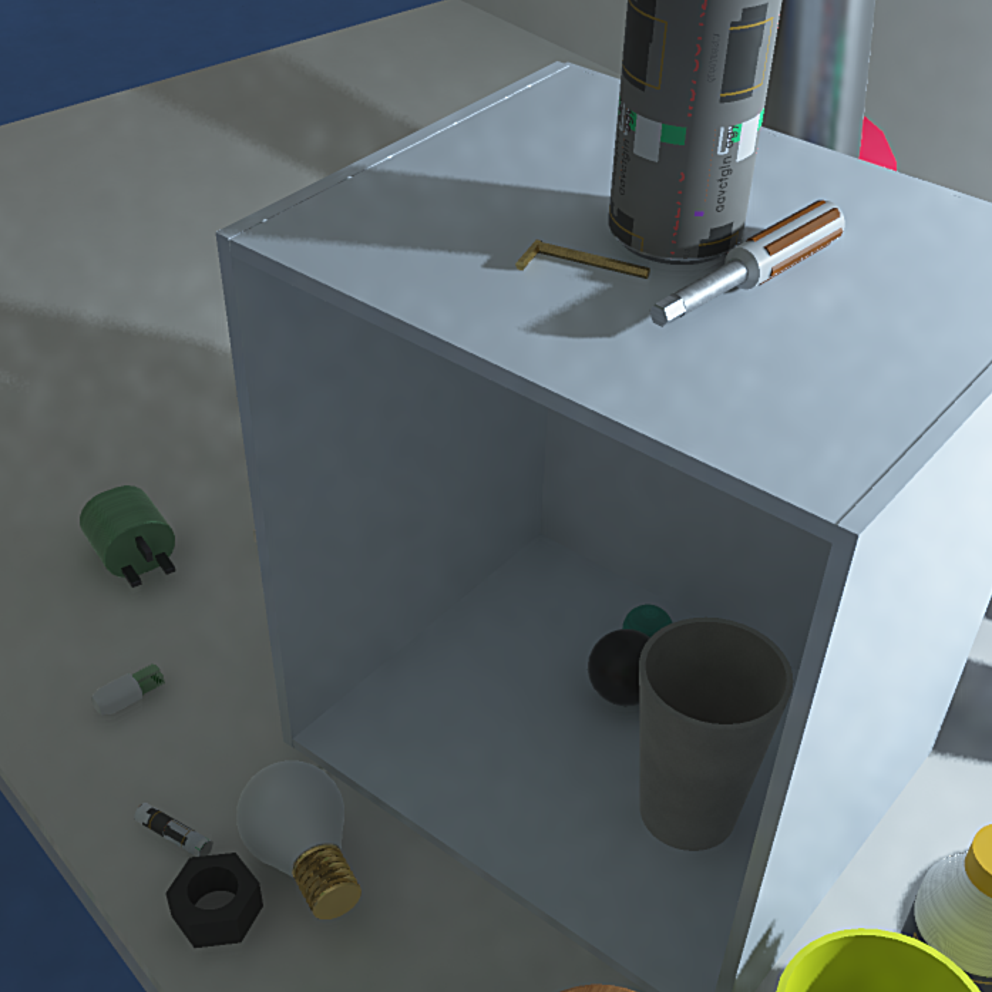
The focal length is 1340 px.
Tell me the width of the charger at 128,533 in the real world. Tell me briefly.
Around 1.7 inches across.
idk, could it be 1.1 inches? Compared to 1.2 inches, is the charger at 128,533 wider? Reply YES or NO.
YES
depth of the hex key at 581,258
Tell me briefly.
Estimated at 20.1 inches.
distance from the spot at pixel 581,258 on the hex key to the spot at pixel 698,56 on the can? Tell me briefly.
3.4 inches or so.
